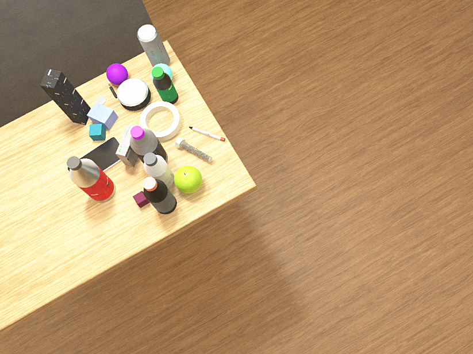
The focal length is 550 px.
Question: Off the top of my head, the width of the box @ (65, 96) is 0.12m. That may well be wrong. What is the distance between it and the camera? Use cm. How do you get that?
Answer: True size ≈ 6.0 cm
Opposite edges: (57, 105), (75, 89)
Size in pixels = √((75 - 57)² + (105 - 89)²) = 24 px
Depth = focal length × true size / size in pixels = 550 × 6.0 / 24 = 137.5 cm
